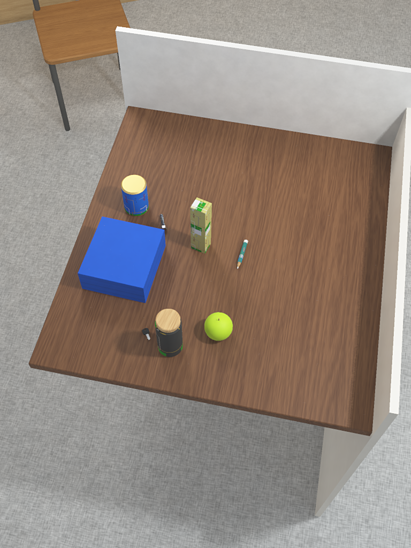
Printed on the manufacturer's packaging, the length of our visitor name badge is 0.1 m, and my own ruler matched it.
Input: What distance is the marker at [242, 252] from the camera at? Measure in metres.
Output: 1.84 m
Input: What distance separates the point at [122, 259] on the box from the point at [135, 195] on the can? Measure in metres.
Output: 0.21 m
